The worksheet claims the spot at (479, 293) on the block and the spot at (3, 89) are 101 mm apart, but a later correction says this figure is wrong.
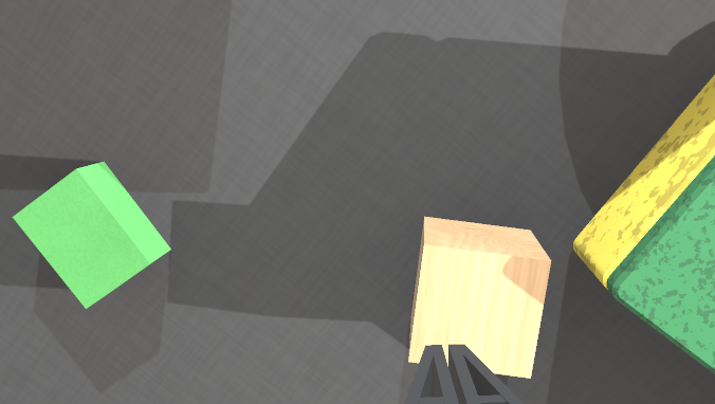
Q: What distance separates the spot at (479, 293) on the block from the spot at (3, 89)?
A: About 139 mm.
